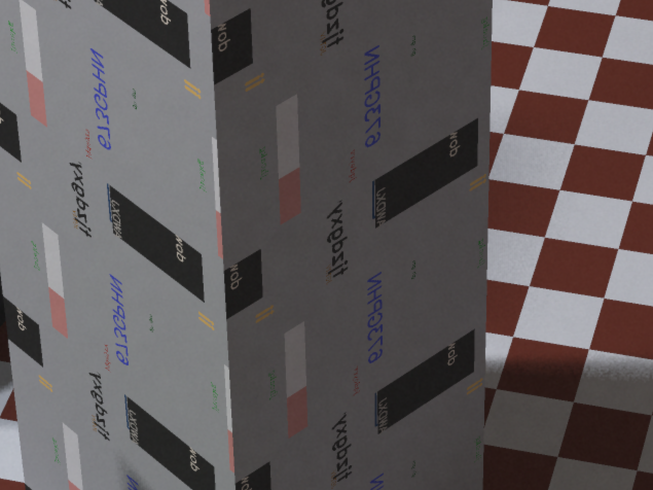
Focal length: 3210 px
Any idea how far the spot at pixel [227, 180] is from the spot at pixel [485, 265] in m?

0.09 m

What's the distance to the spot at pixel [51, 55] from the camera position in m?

0.58 m

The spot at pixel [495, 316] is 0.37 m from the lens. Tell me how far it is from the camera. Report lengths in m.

0.37 m

